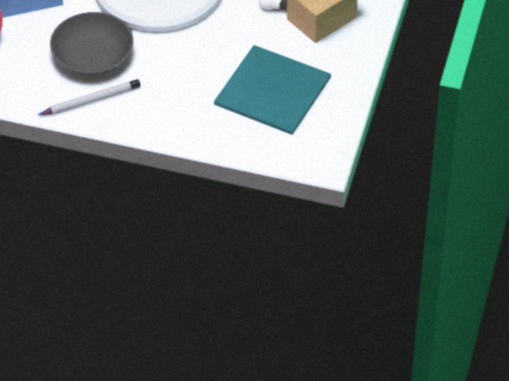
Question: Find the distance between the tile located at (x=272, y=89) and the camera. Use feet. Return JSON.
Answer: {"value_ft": 8.3}

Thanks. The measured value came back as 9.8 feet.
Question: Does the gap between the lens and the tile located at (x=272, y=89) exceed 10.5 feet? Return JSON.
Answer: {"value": false}

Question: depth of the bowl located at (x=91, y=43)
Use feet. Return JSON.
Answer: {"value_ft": 10}

